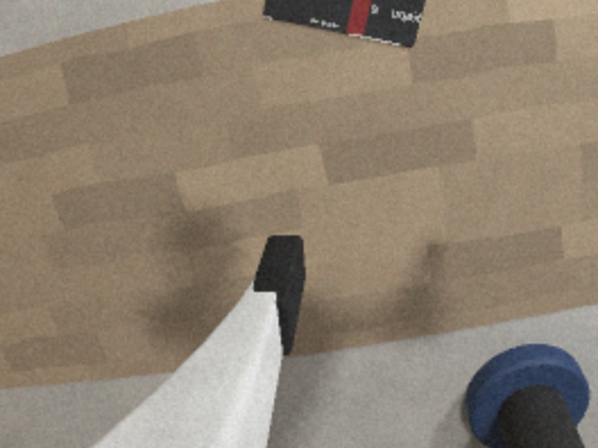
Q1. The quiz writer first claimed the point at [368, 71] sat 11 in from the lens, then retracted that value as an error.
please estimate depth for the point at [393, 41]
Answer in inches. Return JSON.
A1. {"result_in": 14}

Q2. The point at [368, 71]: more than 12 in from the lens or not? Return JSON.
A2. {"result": true}

